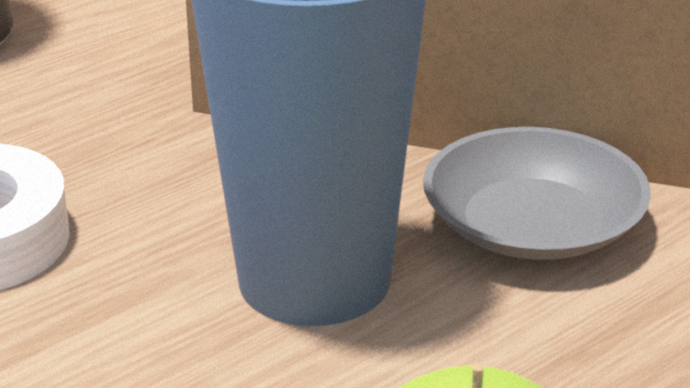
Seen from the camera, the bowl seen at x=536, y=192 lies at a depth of 21 inches.
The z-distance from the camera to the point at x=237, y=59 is 17 inches.
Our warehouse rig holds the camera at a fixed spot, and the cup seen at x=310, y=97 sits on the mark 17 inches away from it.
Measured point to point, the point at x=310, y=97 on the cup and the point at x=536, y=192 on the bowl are 5 inches apart.
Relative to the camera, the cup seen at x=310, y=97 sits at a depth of 17 inches.
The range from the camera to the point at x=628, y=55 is 21 inches.
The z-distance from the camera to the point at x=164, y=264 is 20 inches.
